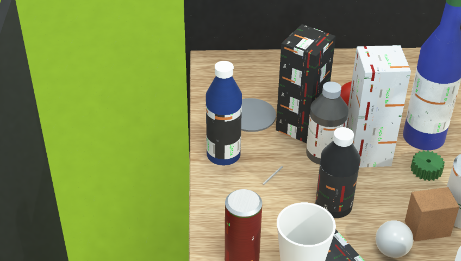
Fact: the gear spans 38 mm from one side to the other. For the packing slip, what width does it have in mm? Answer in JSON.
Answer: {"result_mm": 38}
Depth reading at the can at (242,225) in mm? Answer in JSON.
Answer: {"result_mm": 788}
